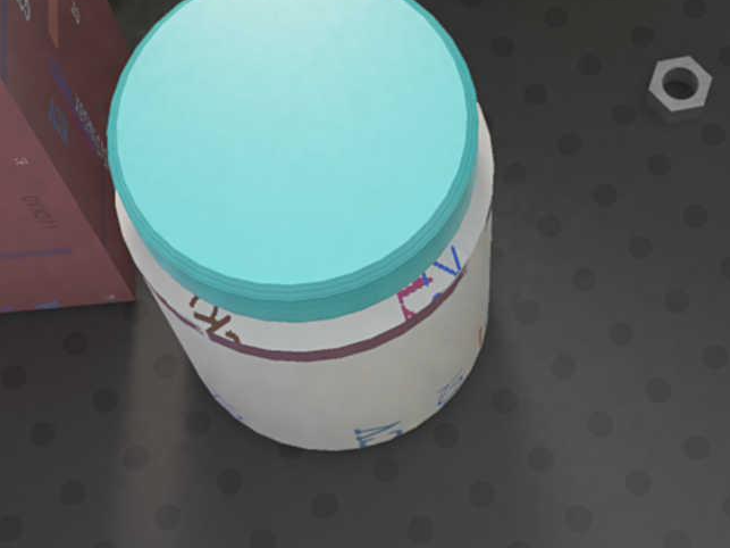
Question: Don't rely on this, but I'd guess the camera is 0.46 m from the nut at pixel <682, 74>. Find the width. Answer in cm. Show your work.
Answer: Distance from the camera ≈ 34.8 cm
Opposite edges: (651, 81), (704, 98)
Size in the image = √((704 - 651)² + (98 - 81)²) = 56 px
Focal length ≈ 1530 px
Real size = distance from the camera · size in the image / focal length = 34.8 · 56 / 1530 = 1.3 cm
